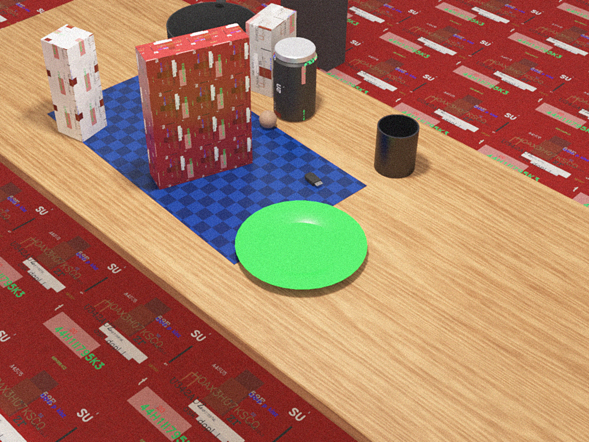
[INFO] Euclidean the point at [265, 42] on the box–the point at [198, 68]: 0.32 m
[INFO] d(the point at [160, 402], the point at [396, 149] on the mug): 0.85 m
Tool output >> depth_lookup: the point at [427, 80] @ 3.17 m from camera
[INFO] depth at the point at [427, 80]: 3.17 m
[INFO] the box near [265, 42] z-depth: 1.85 m
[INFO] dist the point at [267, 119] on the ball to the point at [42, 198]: 1.09 m
